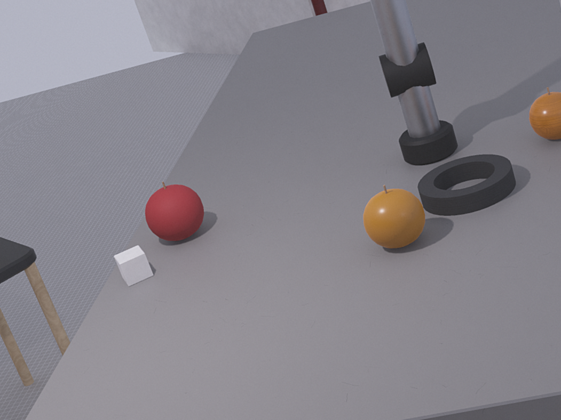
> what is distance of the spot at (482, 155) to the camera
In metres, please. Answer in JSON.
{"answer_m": 1.45}
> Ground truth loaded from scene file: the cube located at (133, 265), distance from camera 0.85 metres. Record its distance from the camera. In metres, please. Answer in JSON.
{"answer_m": 0.85}
